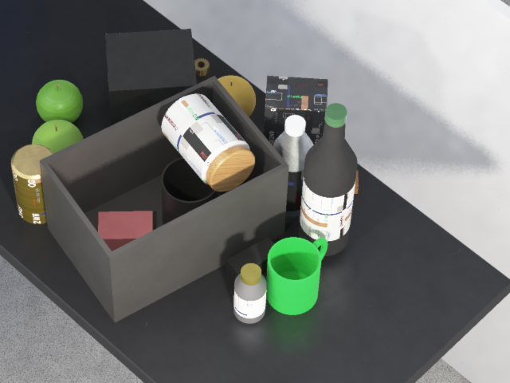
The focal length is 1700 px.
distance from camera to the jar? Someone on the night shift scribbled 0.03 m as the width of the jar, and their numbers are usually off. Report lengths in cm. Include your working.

True span ~ 8.3 cm
Opposite edges: (186, 161), (230, 123)
Span in the image = sqrt((230 - 186)**2 + (161 - 123)**2) = 58 px
Distance from the camera = focal length * true span / span in the image = 1700 * 8.3 / 58 = 243.3 cm
